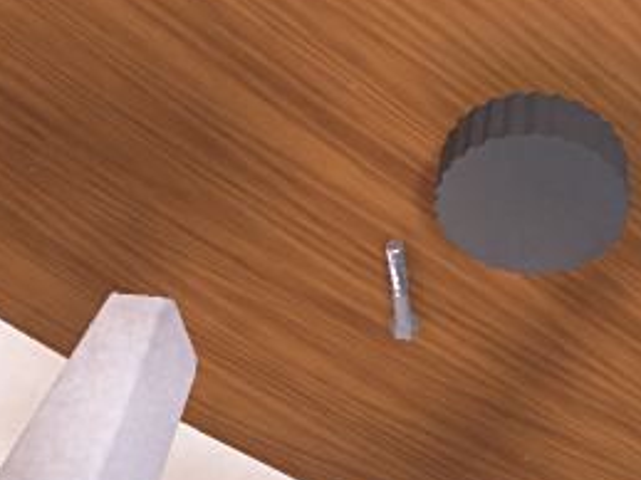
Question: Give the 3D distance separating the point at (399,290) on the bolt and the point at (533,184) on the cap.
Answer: Approx. 5.2 cm.

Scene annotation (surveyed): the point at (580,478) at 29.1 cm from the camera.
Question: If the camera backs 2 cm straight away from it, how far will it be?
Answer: 31.1 cm.

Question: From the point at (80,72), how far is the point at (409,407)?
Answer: Approx. 13.1 cm.

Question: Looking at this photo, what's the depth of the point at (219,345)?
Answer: Approx. 27.1 cm.

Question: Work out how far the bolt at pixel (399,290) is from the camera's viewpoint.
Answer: Approx. 23.3 cm.

